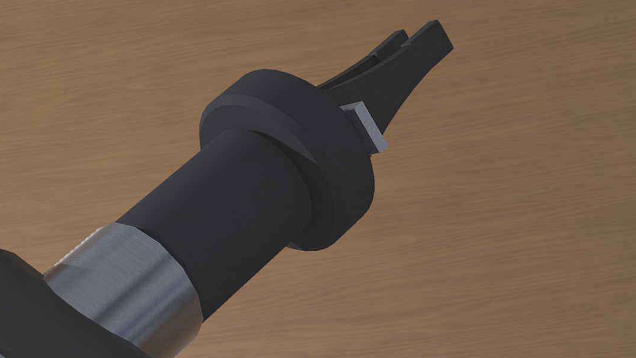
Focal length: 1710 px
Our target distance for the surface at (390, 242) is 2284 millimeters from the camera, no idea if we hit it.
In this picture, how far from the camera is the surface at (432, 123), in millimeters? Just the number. 1710
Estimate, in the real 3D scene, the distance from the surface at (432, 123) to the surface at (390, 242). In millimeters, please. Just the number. 132
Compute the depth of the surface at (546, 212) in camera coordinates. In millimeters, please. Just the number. 1651
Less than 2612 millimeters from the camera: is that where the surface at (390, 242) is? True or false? true
